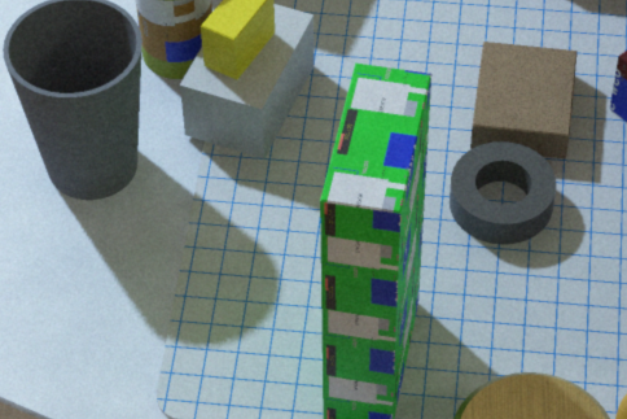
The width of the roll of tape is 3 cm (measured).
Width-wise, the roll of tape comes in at 3 cm.
